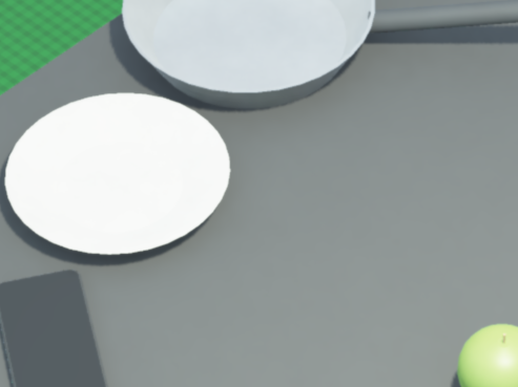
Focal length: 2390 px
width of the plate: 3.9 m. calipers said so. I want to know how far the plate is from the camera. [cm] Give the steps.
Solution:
3.9 m can't be right, so I'll go by the picture.
Physical span ~ 19.8 cm
Opposite edges: (6, 173), (228, 173)
Apparent span = 228 - 6 = 222 px
Depth = focal length * physical span / apparent span = 2390 * 19.8 / 222 = 213.2 cm
